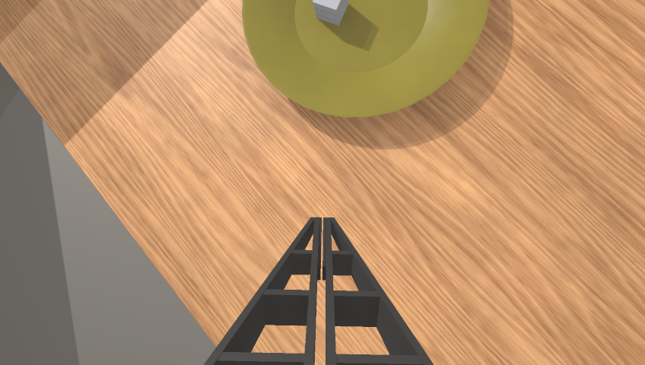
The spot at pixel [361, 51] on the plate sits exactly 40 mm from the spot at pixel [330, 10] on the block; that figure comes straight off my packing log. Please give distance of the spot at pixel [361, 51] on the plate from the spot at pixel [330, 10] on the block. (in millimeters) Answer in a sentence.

As the crow flies, the spot at pixel [361, 51] on the plate to the spot at pixel [330, 10] on the block is 40 mm.

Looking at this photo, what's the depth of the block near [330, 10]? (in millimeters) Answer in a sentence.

The range from the camera to the block near [330, 10] is 238 mm.

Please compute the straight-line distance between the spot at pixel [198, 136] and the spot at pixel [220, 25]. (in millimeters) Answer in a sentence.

The direct distance between the spot at pixel [198, 136] and the spot at pixel [220, 25] works out to 105 mm.

